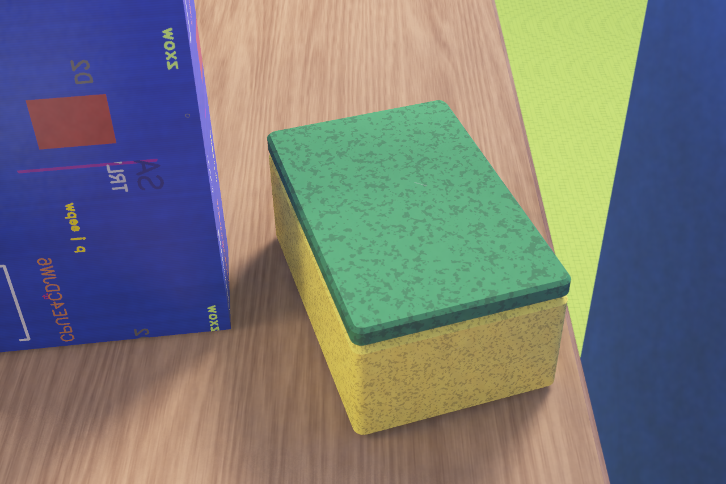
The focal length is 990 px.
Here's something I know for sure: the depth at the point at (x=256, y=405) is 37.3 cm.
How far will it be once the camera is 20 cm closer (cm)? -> 17.3 cm
